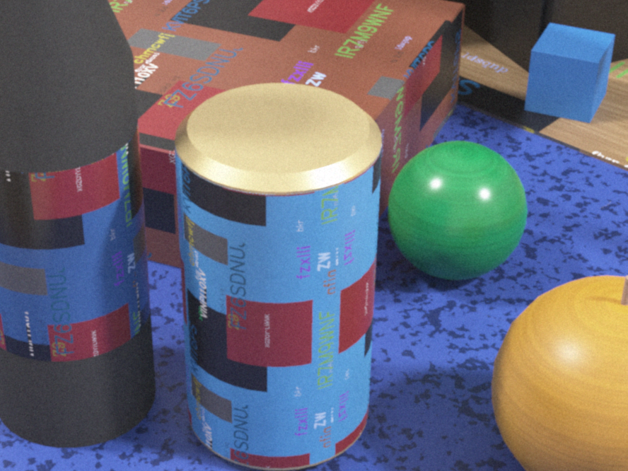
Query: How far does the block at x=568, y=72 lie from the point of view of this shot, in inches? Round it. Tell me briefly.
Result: That's 27 in.
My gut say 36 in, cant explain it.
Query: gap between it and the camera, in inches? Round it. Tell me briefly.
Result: Approximately 27 in.
